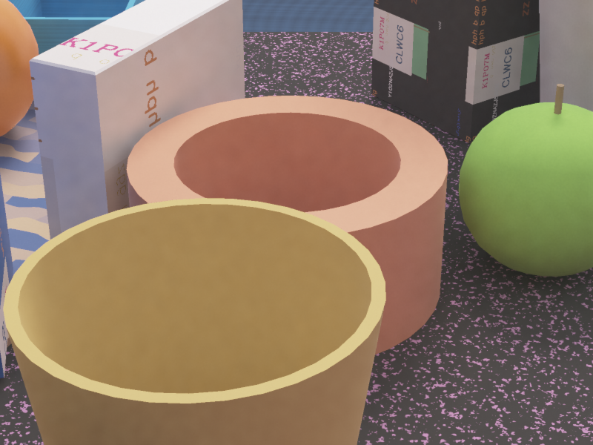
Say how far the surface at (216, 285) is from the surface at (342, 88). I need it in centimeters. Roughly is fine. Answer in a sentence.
The straight-line distance between the surface at (216, 285) and the surface at (342, 88) is 30 cm.
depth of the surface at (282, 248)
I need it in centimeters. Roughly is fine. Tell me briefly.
The scene depth at the surface at (282, 248) is 29 cm.
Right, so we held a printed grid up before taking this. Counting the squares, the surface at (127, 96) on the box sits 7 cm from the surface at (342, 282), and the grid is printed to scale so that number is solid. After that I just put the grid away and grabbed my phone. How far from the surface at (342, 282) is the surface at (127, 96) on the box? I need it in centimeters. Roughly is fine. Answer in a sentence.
The vector from the surface at (127, 96) on the box to the surface at (342, 282) has a length of 7 cm.
